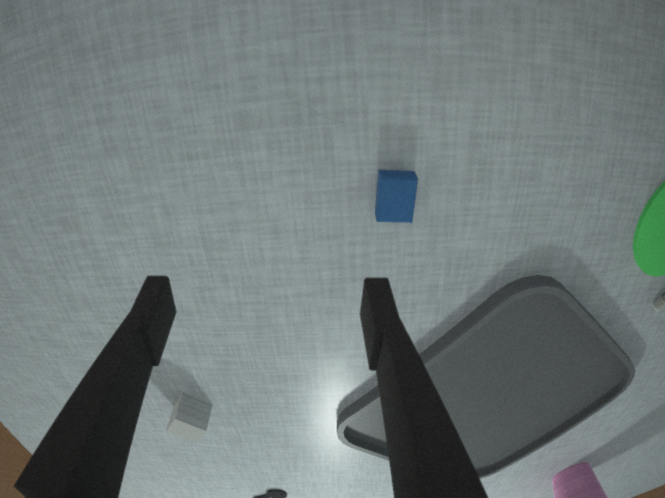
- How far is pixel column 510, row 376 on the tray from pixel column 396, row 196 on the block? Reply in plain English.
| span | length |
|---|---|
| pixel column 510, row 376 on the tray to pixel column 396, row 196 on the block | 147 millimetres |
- Measured point to point, pixel column 510, row 376 on the tray and pixel column 396, row 196 on the block are 147 millimetres apart.
